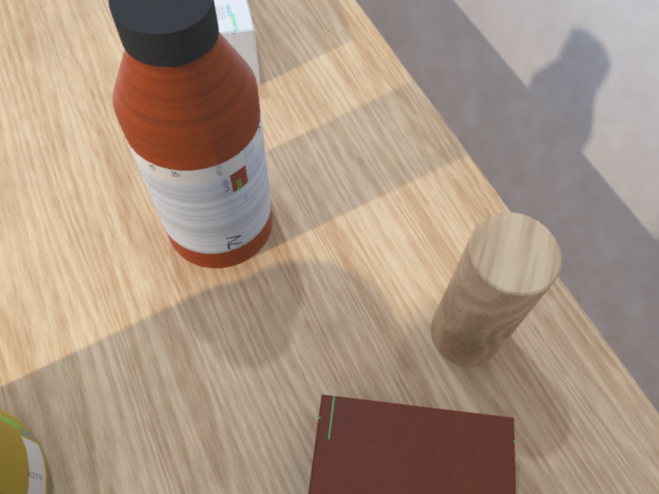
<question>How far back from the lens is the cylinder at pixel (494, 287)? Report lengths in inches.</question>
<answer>Depth: 7.7 inches.</answer>
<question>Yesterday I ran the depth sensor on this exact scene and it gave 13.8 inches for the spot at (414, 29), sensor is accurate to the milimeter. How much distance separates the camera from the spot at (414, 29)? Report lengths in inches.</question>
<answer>That's given as 13.8 inches.</answer>
